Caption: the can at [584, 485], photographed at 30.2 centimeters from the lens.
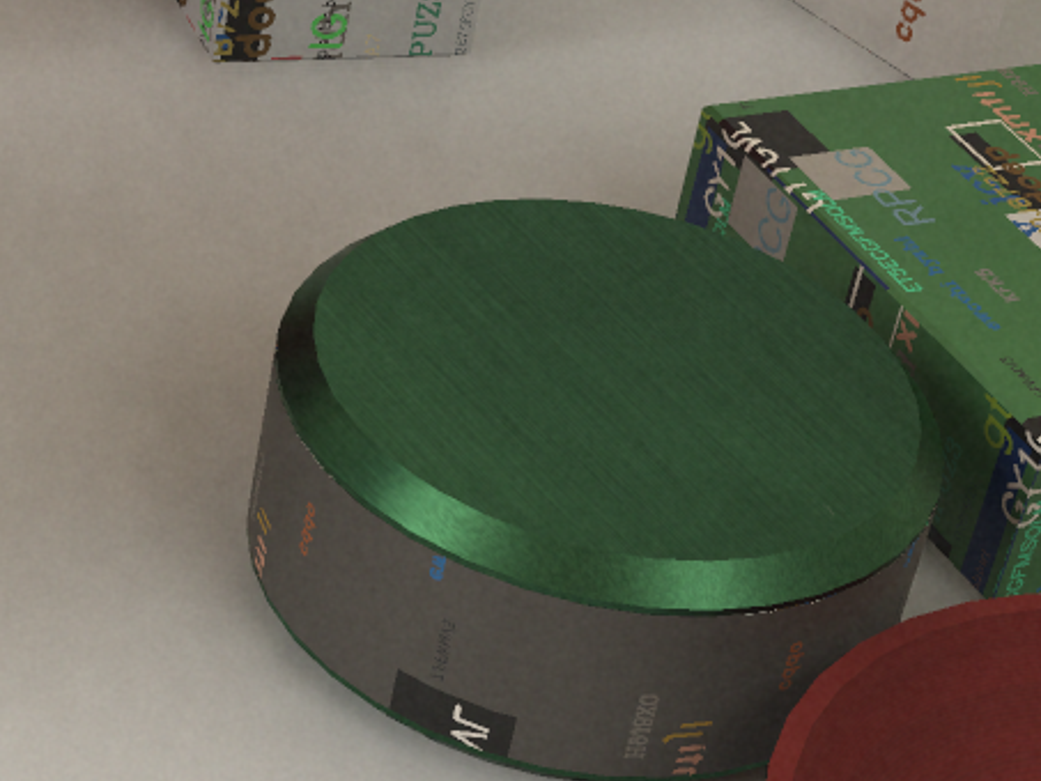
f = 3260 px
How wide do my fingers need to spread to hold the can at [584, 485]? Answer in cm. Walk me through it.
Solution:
Distance = 30.2 cm (as stated)
Endpoints: (259, 434), (920, 551)
Apparent size = sqrt((920 - 259)^2 + (551 - 434)^2) = 671 px
True size = distance * apparent size / focal length = 30.2 * 671 / 3260 = 6.2 cm
